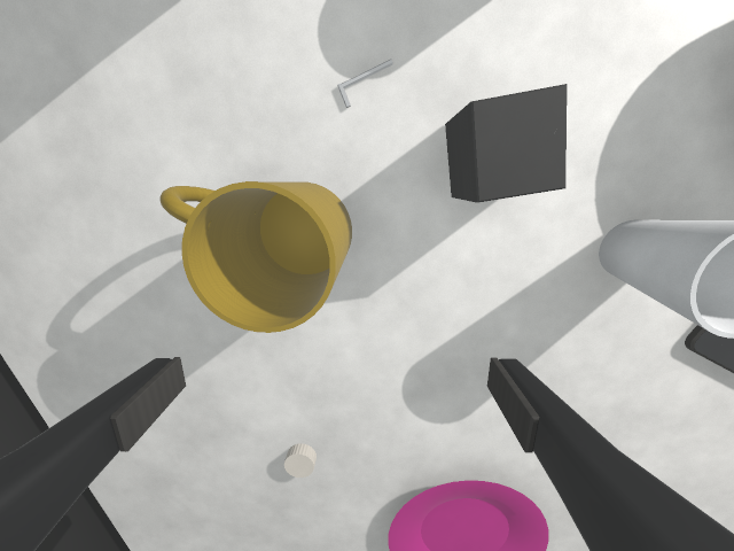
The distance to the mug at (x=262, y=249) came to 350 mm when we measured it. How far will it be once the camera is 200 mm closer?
150 mm

